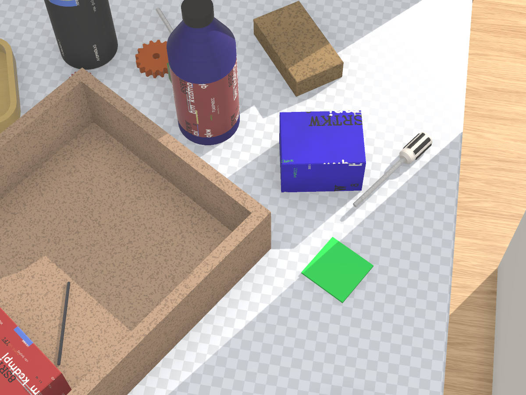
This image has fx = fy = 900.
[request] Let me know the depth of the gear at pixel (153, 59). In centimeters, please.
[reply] about 102.2 centimetres
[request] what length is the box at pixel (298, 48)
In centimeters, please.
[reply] about 10.6 centimetres
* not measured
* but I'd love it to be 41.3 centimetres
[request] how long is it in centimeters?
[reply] about 10.6 centimetres
